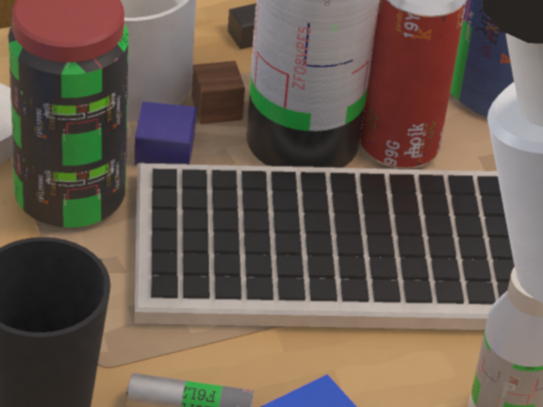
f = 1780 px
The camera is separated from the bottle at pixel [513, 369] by 38.4 inches.
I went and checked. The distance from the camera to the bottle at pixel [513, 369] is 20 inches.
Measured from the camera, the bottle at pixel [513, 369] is 20 inches away.
